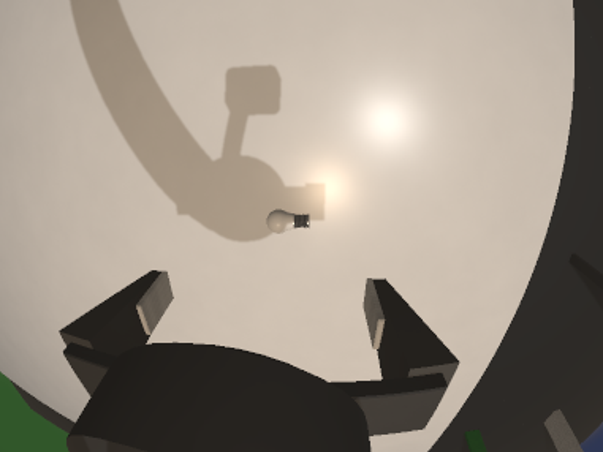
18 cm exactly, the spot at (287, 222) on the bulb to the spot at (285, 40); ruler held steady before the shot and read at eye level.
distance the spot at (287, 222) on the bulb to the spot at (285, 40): 18 cm
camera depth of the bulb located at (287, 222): 29.8 cm
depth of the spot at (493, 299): 34 cm
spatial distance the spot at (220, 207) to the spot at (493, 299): 36.6 cm
